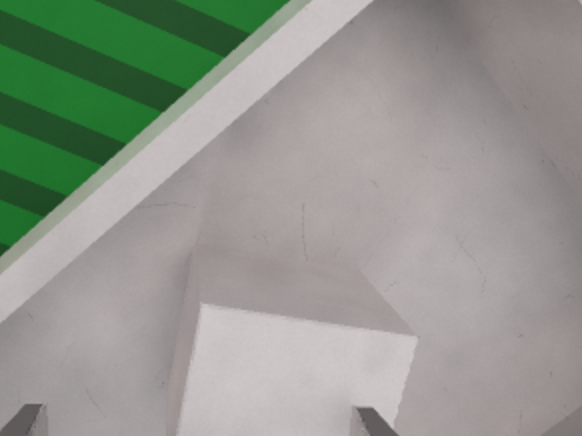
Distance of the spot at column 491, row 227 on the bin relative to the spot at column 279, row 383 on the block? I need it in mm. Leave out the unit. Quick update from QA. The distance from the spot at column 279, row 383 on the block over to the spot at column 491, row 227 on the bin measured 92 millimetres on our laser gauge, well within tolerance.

92

